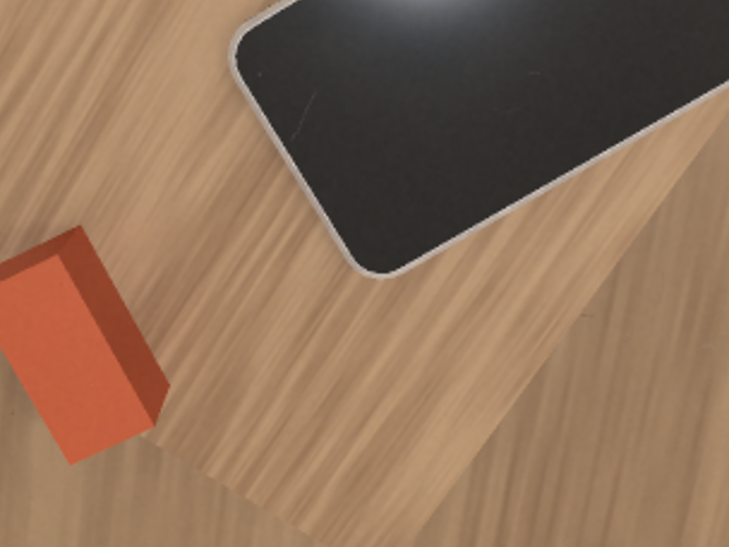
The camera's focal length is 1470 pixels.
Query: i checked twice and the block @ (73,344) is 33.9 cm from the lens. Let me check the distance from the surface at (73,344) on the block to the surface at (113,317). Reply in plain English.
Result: Straight line: 1.6 cm.
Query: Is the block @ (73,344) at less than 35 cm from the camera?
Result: Yes.
